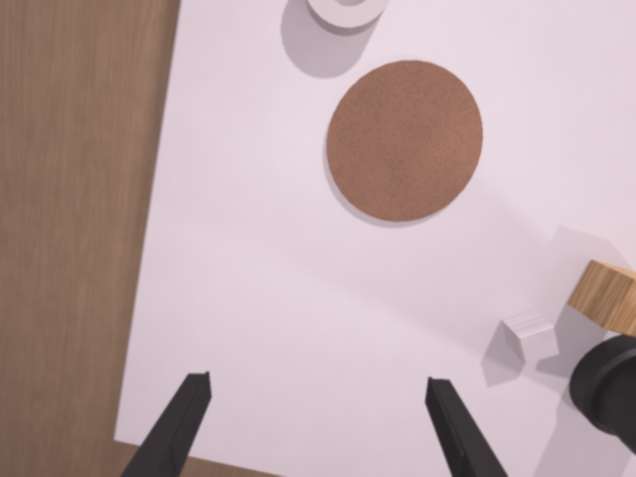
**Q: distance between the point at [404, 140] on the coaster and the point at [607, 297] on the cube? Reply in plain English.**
It comes to 6.9 inches.

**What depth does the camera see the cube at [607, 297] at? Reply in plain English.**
The depth is 9.2 inches.

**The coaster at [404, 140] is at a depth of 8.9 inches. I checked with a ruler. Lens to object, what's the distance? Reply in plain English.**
The camera is 8.9 inches from the coaster at [404, 140].

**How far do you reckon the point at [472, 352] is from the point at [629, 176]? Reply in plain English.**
Straight line: 6.7 inches.

